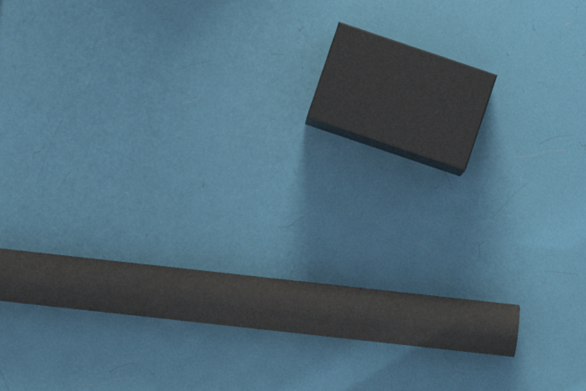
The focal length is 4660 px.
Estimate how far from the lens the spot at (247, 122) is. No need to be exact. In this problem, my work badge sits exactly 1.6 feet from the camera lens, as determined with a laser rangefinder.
7 feet
